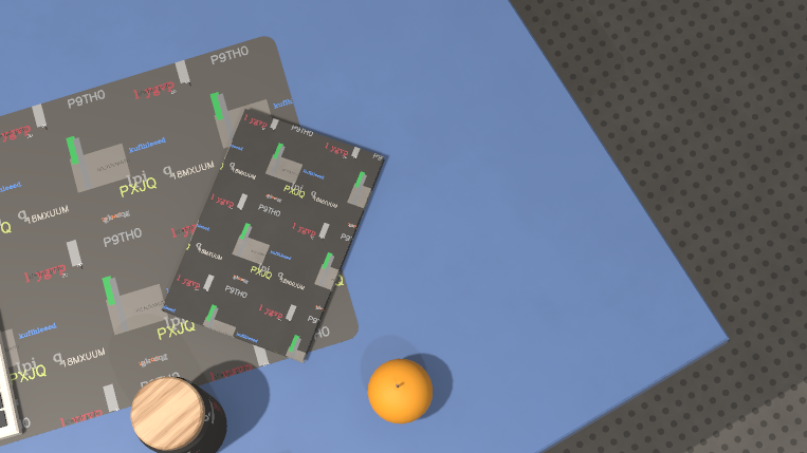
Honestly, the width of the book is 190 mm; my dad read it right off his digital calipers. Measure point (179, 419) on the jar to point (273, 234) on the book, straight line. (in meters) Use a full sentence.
The Euclidean distance from point (179, 419) on the jar to point (273, 234) on the book measures 0.29 m.

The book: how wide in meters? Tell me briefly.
For the book, the width is 0.19 m.

